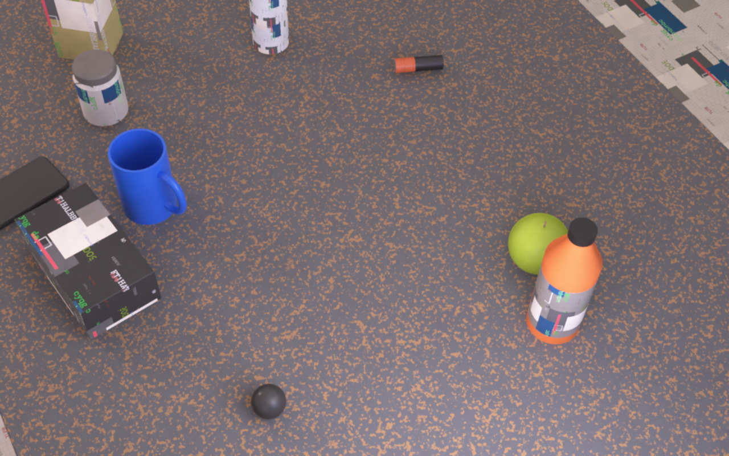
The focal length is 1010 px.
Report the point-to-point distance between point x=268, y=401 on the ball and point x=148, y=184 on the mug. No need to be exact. Around 0.32 metres.
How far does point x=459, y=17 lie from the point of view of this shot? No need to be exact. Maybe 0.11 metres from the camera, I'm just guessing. It's about 1.54 metres away.
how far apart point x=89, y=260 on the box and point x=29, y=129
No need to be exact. Around 0.3 metres.
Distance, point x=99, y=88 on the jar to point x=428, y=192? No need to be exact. It's about 0.46 metres.
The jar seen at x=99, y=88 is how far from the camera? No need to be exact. That's 1.33 metres.
